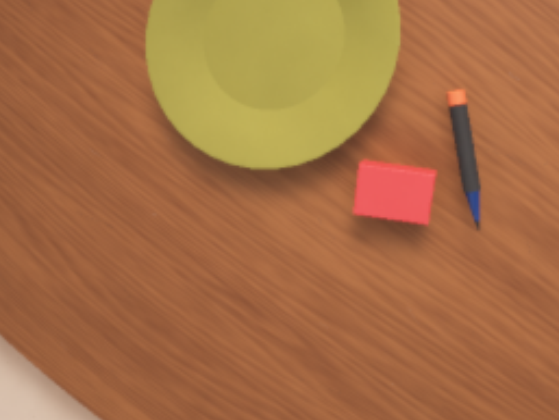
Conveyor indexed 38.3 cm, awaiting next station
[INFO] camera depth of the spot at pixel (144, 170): 49 cm
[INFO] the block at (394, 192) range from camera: 40.9 cm
